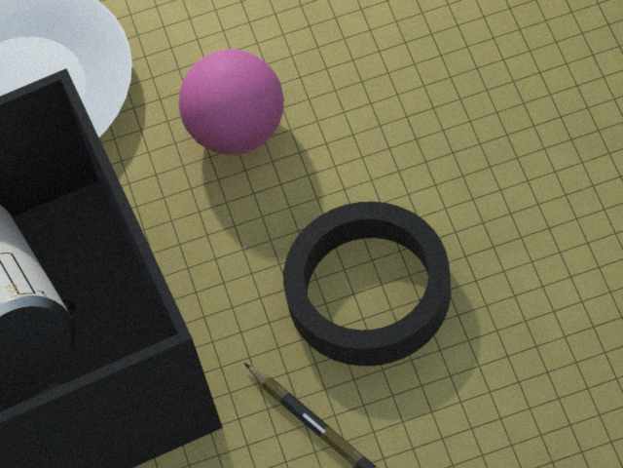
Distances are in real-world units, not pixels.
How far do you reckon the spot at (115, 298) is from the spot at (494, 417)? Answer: 9.7 in
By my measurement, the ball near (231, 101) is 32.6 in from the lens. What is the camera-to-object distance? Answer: 32.6 in
